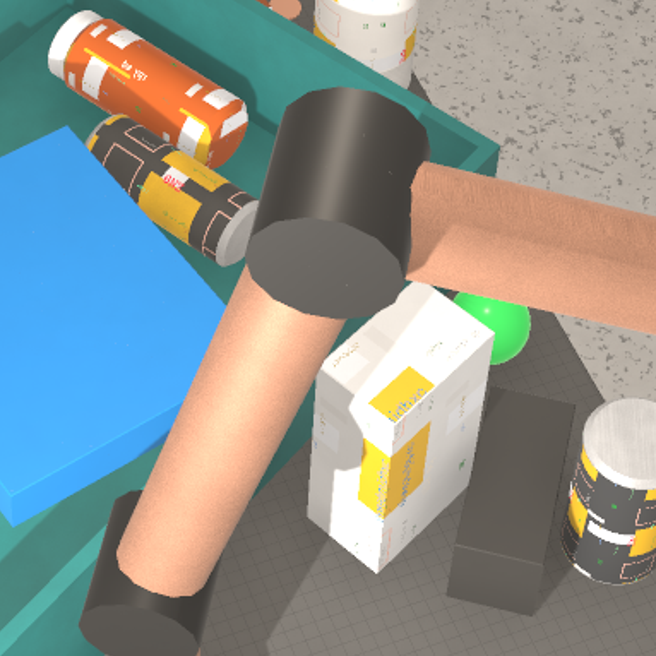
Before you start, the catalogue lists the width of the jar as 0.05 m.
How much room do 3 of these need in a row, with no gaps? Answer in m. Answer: 0.15 m
